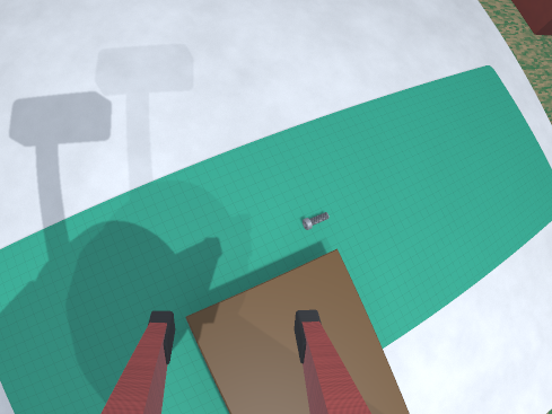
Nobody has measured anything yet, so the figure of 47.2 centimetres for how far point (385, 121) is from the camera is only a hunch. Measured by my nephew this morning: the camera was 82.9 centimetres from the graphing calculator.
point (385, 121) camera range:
37.3 centimetres
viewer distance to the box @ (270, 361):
26 centimetres
